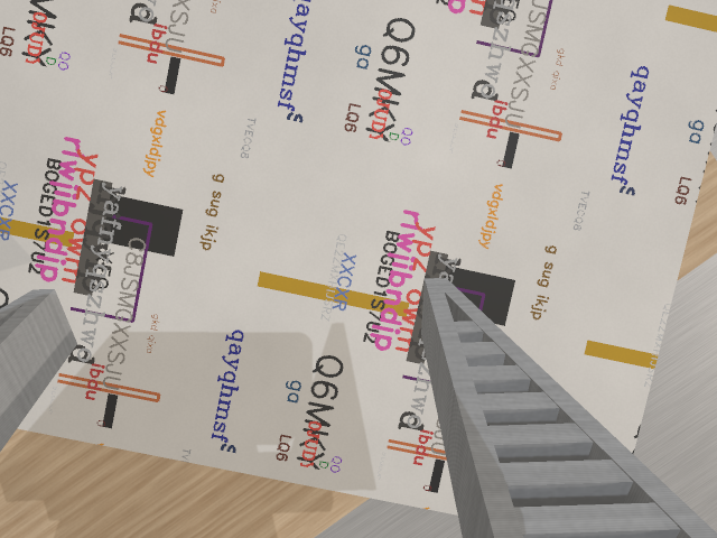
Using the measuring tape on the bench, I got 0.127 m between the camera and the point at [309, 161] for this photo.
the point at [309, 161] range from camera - 0.127 m
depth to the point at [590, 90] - 0.127 m
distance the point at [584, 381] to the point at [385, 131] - 0.087 m
